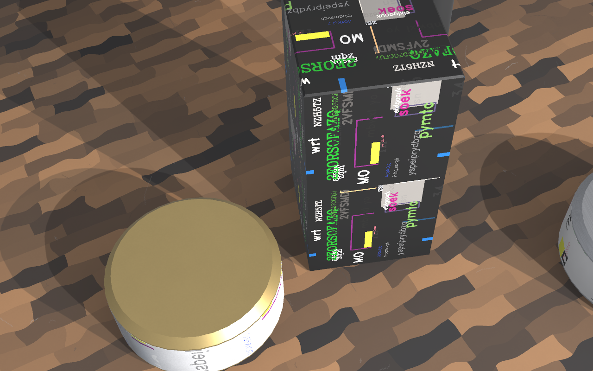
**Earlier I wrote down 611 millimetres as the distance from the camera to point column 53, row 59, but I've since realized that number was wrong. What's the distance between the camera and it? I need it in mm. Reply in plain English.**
The camera is 496 millimetres from point column 53, row 59.

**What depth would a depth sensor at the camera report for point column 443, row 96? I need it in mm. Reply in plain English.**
Maybe 297 millimetres.

